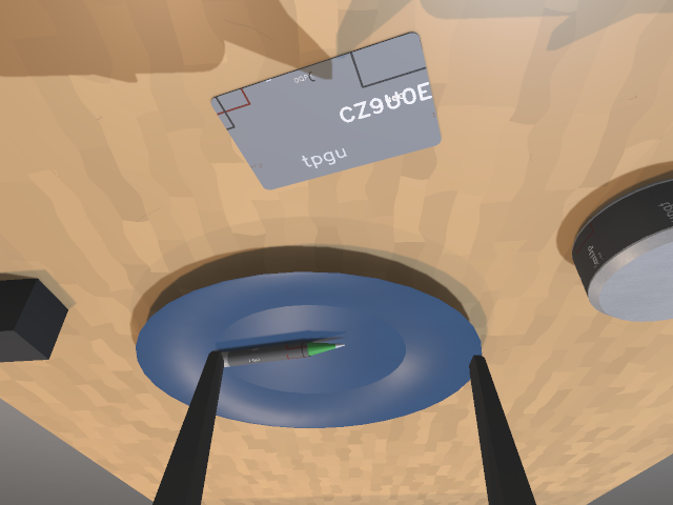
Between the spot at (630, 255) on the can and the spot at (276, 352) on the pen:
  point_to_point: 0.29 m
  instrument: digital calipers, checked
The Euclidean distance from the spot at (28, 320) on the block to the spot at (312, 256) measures 0.216 m.
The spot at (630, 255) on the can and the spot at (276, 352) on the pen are 0.29 m apart.
